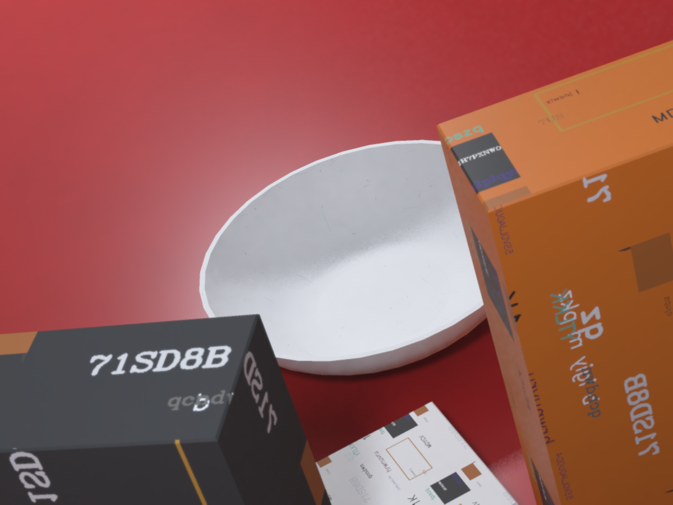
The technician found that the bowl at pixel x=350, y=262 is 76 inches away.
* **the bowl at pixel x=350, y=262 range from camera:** 76 inches
